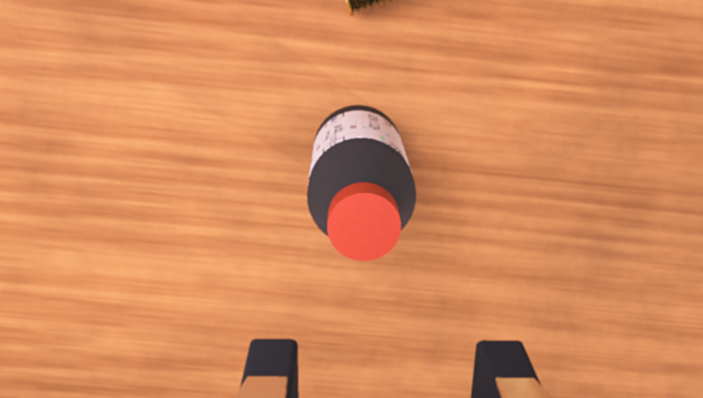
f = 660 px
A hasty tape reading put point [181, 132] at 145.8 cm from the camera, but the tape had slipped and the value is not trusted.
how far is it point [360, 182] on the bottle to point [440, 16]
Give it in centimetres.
12.9cm
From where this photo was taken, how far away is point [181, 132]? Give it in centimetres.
37.5cm
